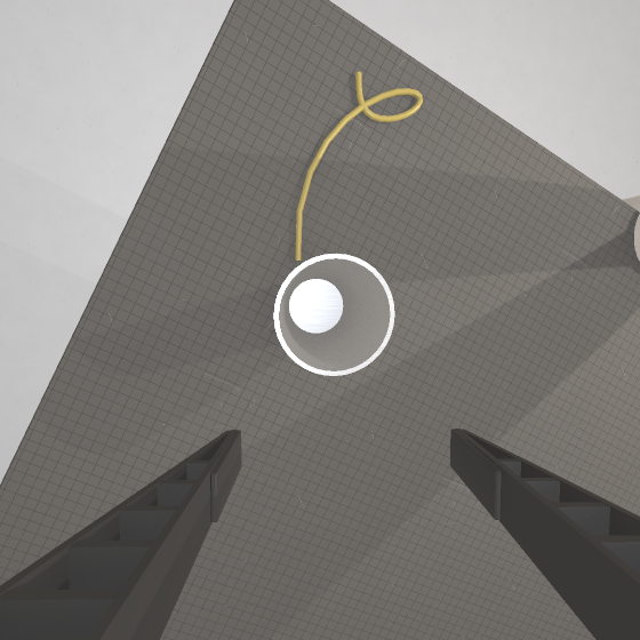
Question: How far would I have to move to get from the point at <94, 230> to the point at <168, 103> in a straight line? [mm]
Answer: 466 mm.

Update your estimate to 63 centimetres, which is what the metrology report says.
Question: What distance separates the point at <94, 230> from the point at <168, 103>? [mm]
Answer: 630 mm.

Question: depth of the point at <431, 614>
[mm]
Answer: 487 mm.

